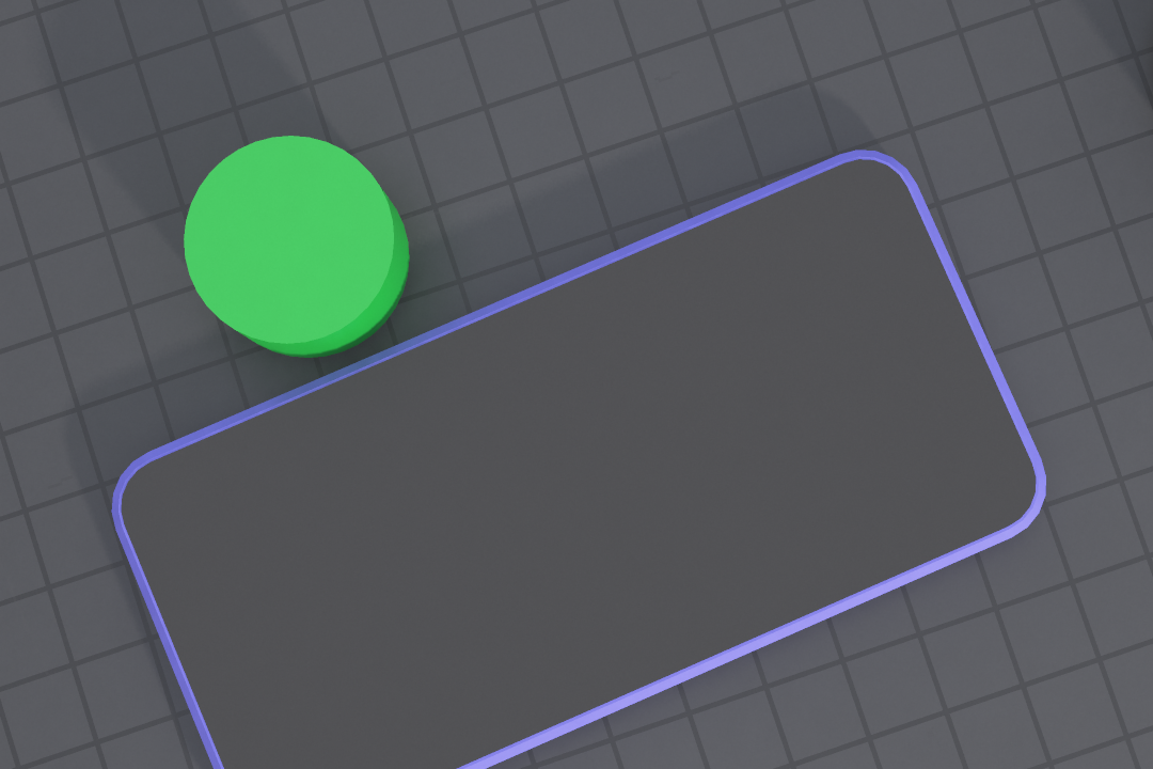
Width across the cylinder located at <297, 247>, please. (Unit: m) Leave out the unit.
0.04
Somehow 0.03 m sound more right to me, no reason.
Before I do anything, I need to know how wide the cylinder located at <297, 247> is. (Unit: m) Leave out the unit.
0.04
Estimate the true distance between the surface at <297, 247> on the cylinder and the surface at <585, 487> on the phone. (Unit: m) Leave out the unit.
0.06
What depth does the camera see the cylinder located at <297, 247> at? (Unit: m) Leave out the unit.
0.38
